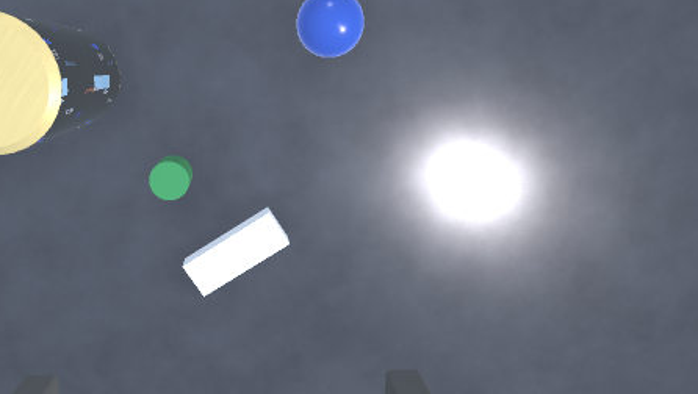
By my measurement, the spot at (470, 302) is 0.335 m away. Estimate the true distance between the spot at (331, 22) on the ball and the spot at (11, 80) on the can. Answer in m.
0.143 m
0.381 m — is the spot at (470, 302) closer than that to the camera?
Yes
